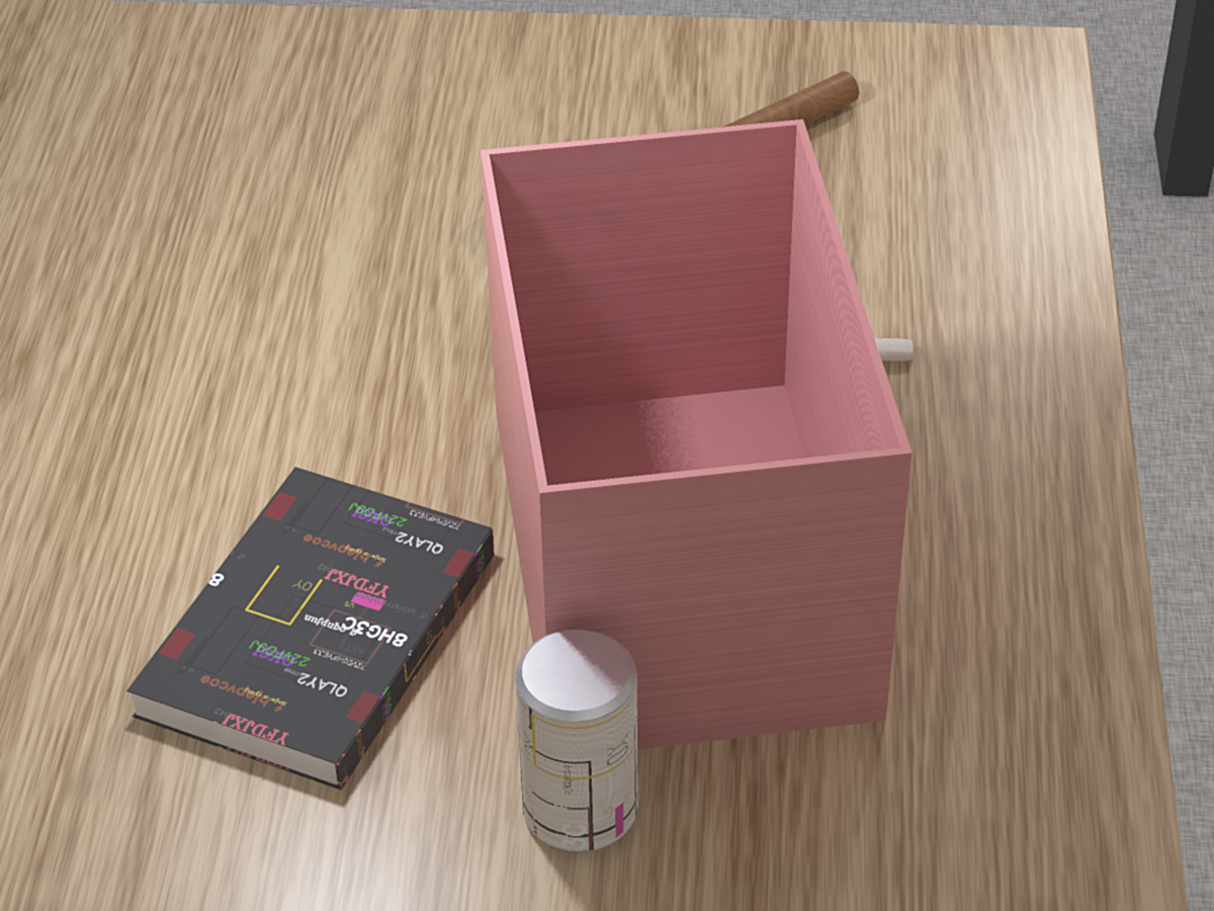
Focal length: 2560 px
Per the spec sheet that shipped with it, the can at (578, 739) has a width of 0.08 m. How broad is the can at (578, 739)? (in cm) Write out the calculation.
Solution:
Actual size ≈ 8.0 cm (given)
So the width is 8.0 cm.
